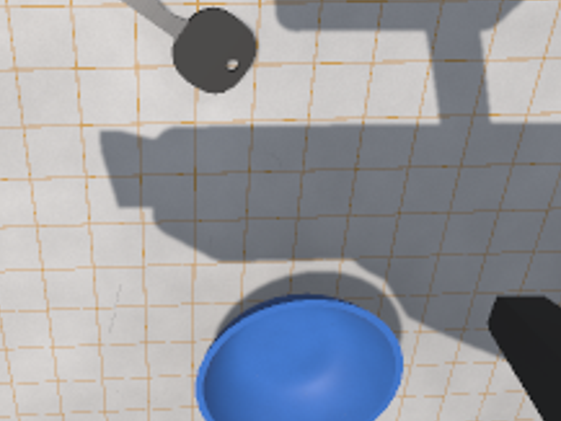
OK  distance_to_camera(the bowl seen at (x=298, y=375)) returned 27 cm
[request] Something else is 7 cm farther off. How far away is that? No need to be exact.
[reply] 34 cm
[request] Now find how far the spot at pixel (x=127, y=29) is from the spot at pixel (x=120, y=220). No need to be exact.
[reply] 7 cm
